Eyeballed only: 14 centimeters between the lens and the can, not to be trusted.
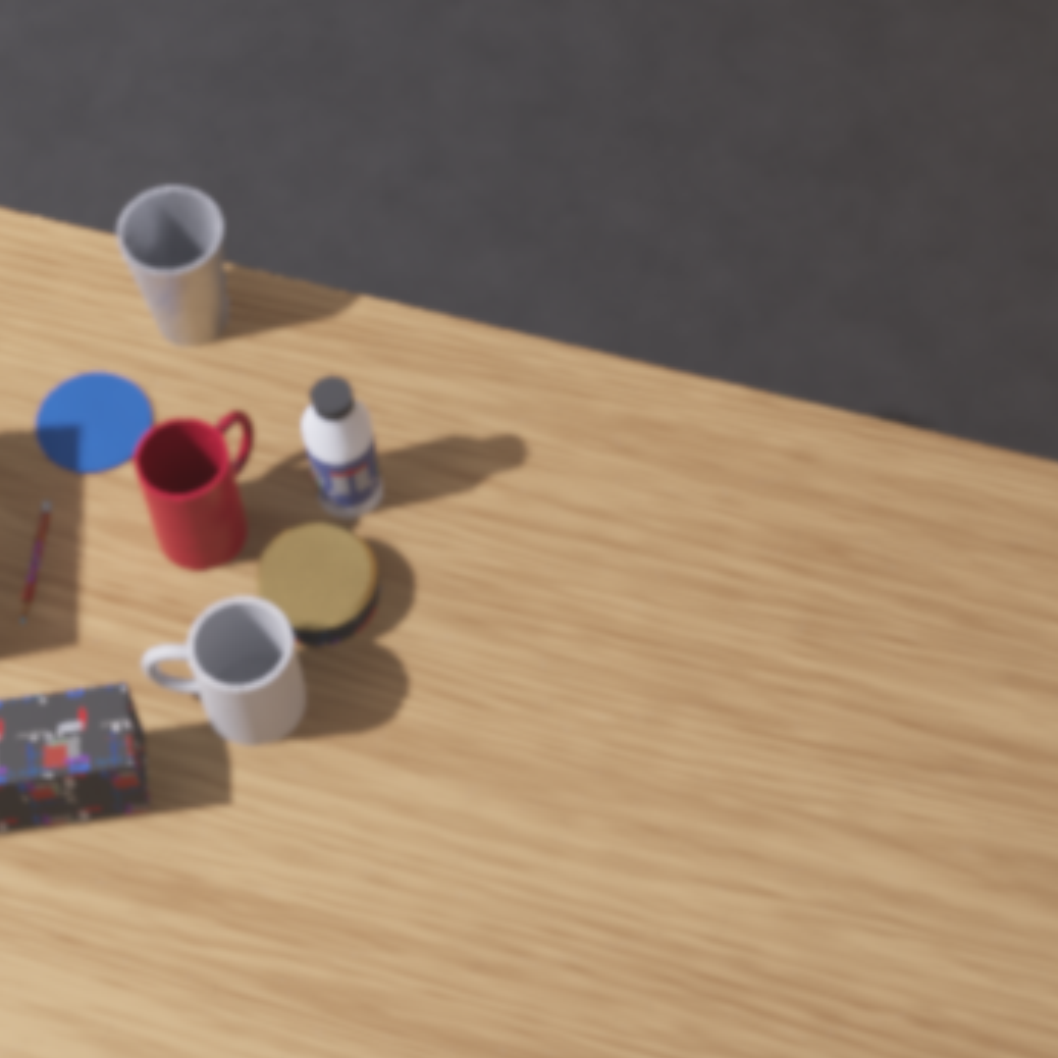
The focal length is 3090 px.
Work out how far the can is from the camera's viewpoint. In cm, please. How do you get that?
Real size ≈ 7.6 cm
Endpoints: (281, 613), (365, 547)
Apparent size = √((365 − 281)² + (613 − 547)²) = 107 px
Depth = focal length × real size ÷ apparent size = 3090 × 7.6 ÷ 107 = 219.5 cm
